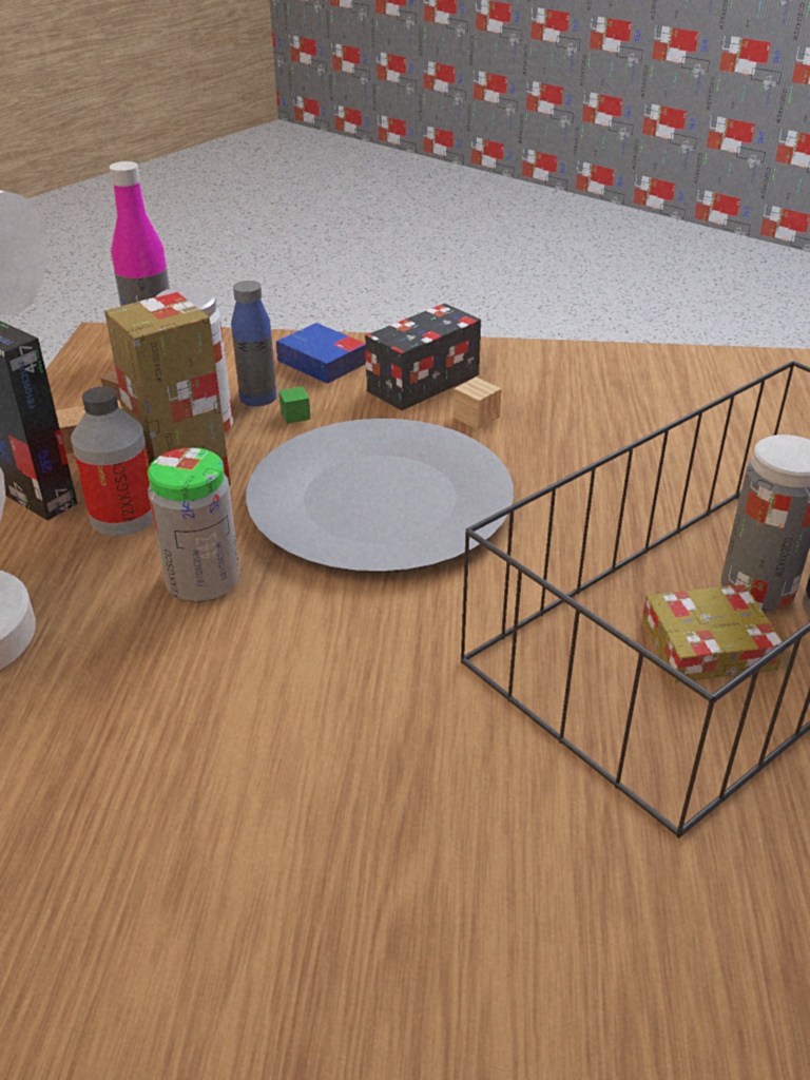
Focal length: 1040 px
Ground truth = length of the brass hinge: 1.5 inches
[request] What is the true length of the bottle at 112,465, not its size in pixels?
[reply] 5.6 inches
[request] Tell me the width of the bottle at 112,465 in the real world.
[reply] 2.5 inches
